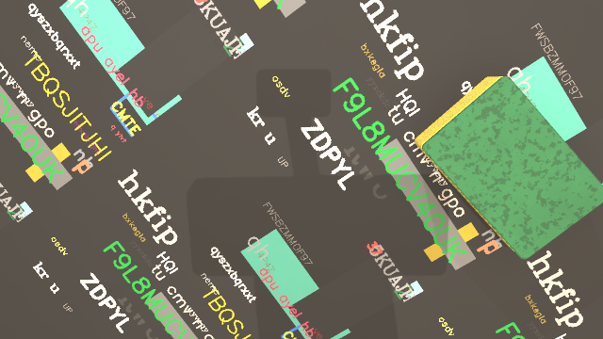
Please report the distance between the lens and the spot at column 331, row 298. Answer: Approximately 14.9 inches.
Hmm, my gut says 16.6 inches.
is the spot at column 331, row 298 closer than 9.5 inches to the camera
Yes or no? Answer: No.
